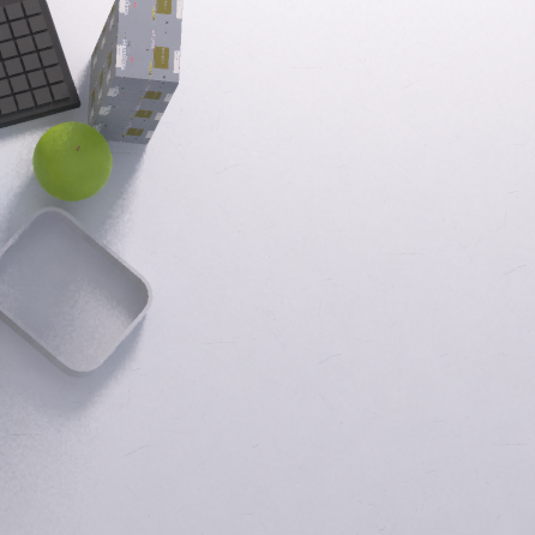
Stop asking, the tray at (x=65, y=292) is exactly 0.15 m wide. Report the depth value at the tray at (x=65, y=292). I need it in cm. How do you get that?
Physical span ≈ 15.0 cm (given)
Opposite edges: (7, 243), (123, 341)
Span in the image = sqrt((123 - 7)^2 + (341 - 243)^2) = 152 px
Focal length ≈ 3350 px
Distance = focal length * physical span / span in the image = 3350 * 15.0 / 152 = 330.6 cm
